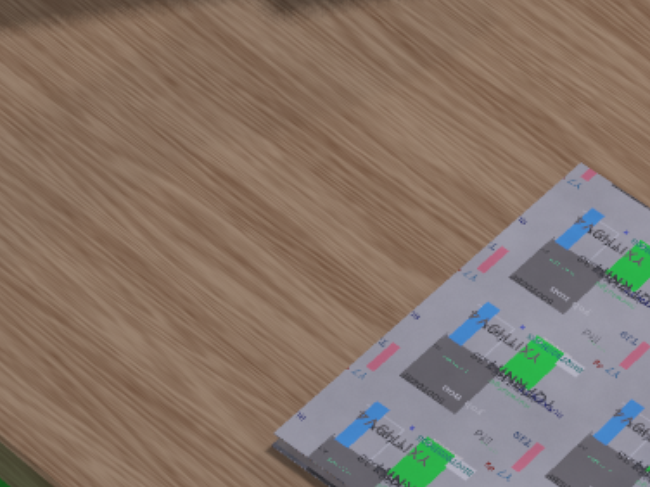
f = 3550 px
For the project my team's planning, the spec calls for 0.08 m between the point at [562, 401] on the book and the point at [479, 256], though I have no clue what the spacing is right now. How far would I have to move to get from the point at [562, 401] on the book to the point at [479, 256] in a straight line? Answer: Just about 0.1 m.
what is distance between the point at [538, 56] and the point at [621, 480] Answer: Straight line: 0.29 m.
